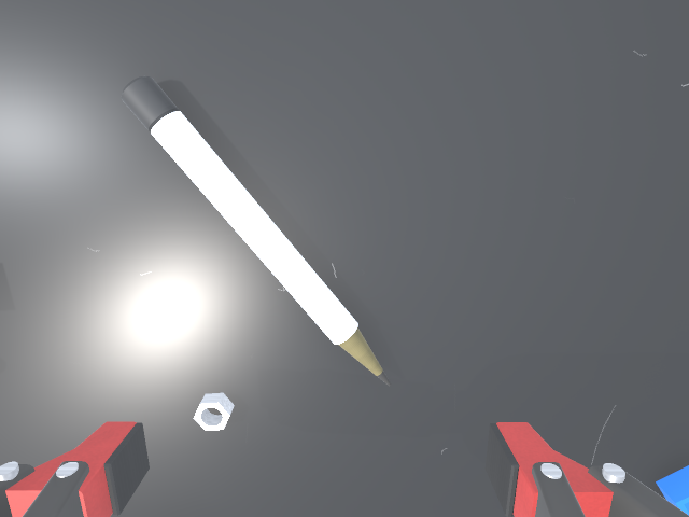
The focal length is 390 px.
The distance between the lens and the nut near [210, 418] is 16.1 centimeters.
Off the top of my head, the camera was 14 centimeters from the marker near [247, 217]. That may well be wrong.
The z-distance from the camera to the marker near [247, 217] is 13 centimeters.
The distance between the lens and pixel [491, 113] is 13.2 centimeters.
